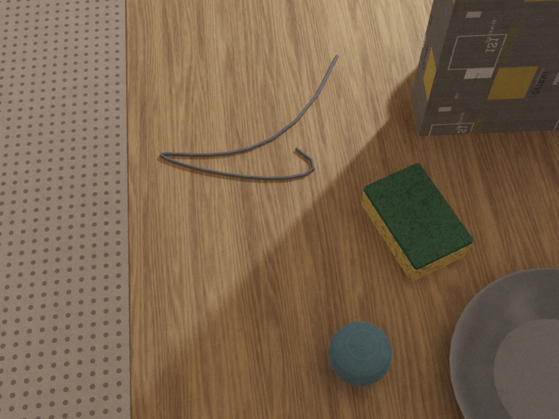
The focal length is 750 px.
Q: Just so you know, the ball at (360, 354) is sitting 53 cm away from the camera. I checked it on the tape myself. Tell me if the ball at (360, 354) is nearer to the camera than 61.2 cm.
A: Yes
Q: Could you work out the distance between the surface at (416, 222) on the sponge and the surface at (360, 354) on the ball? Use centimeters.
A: 12.8 cm
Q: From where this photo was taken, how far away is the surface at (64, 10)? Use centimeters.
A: 181.4 cm
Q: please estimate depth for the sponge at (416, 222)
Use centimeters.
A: 60.1 cm
